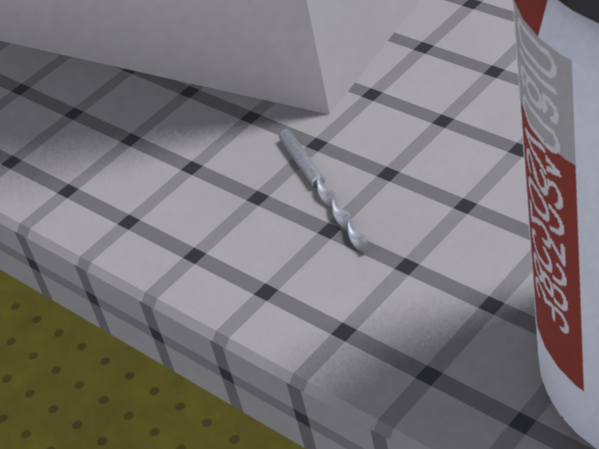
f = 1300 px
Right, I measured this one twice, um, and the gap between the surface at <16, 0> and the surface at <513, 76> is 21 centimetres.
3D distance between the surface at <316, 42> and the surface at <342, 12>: 2 centimetres
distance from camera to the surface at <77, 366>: 205.6 centimetres
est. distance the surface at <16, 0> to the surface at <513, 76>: 21 centimetres
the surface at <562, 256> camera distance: 31.6 centimetres
